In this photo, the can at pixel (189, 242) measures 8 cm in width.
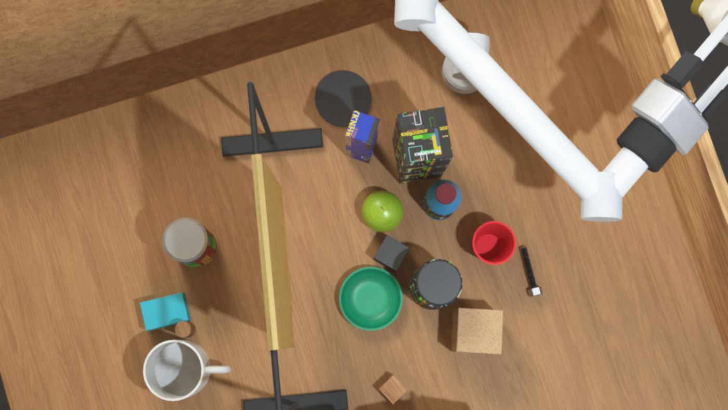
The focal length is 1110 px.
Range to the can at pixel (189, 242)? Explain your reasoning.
Real span = 8.0 cm (given)
Endpoints: (179, 262), (199, 223)
Apparent span = sqrt((199 - 179)^2 + (262 - 223)^2) = 44 px
Distance = focal length * real span / apparent span = 1110 * 8.0 / 44 = 201.8 cm
